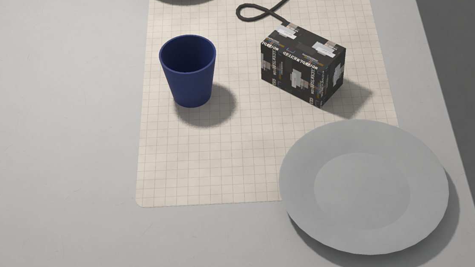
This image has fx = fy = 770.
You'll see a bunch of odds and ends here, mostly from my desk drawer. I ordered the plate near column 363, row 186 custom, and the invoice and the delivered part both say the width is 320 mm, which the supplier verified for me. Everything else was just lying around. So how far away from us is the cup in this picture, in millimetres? 1652
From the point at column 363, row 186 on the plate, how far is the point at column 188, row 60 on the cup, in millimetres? 469
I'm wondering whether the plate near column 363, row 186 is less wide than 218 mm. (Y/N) N
